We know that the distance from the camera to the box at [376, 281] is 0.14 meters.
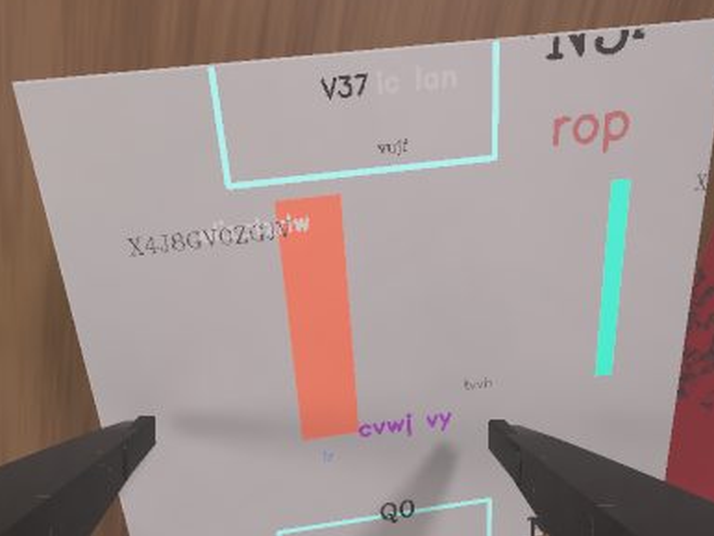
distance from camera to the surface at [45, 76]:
0.192 meters
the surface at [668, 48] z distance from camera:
0.137 meters
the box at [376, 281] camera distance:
0.14 meters
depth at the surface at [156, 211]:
0.123 meters
